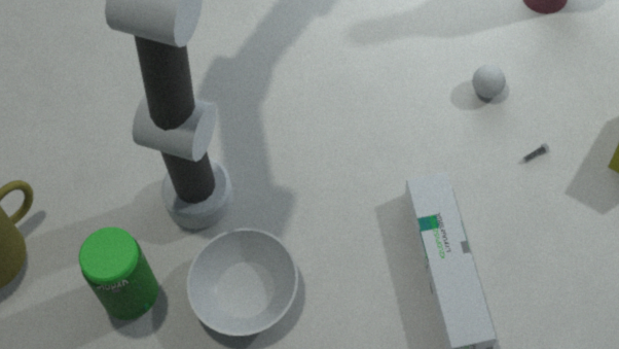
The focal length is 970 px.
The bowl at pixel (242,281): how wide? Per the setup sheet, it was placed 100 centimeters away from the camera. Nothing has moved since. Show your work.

Depth = 100.0 cm (your figure)
Edges: (187, 281), (297, 281)
Size in the image = 297 − 187 = 110 px
True size = depth × size in the image / focal length = 100.0 × 110 / 970 = 11.3 cm
